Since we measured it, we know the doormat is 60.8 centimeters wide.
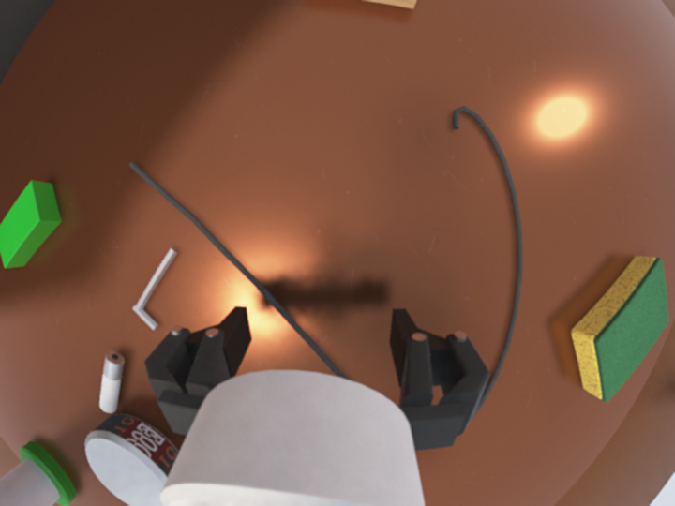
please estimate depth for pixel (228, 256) I'd say 15.9 centimeters.
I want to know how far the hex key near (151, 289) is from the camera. Depth: 15.9 centimeters.
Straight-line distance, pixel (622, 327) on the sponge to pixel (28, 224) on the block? It comes to 43.8 centimeters.
